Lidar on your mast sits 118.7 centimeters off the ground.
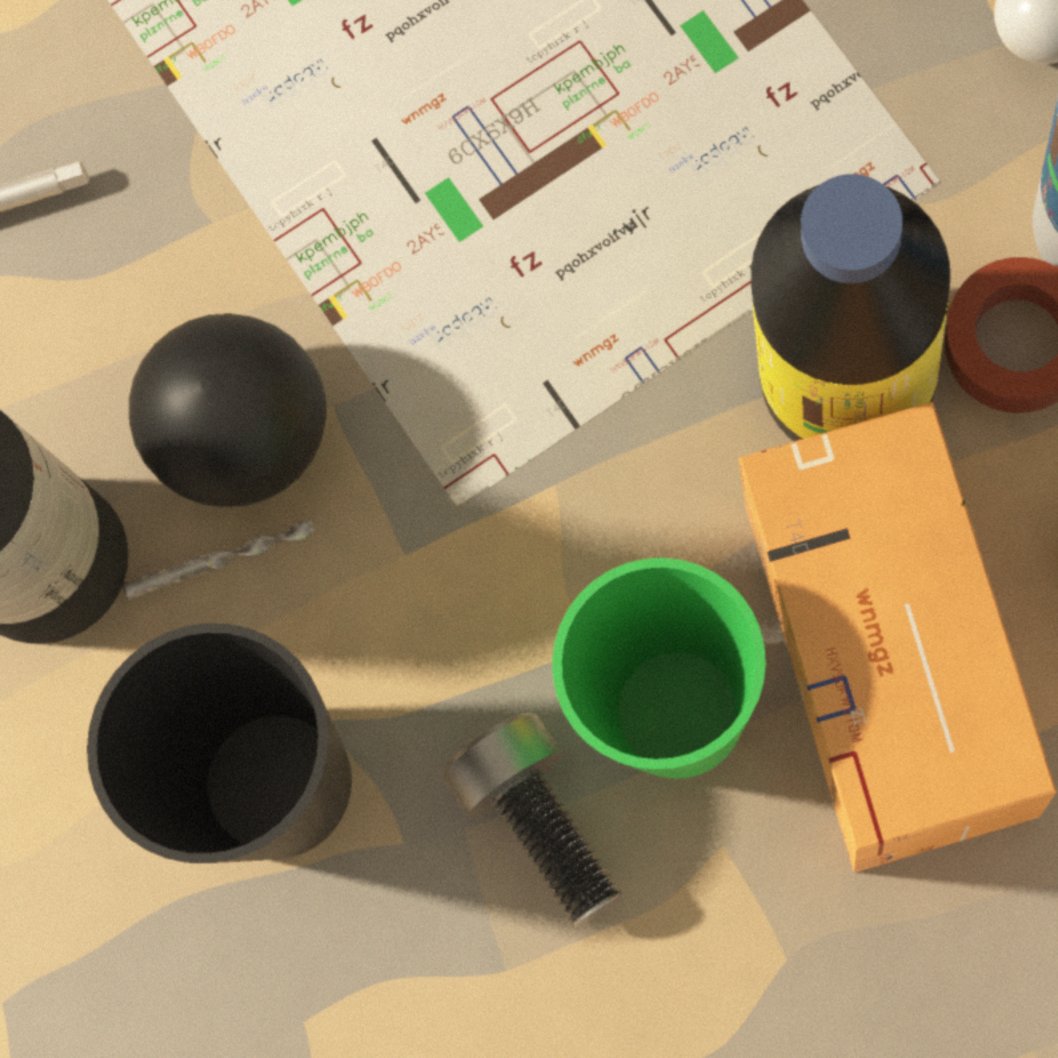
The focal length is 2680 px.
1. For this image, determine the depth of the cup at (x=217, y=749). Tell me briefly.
92.3 centimeters from the camera.
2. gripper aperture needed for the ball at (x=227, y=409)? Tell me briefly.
It's about 6.5 centimeters across.
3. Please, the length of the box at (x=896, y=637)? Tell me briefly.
Roughly 14 centimeters.
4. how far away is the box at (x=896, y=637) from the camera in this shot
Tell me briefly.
Somewhere near 85.8 centimeters.
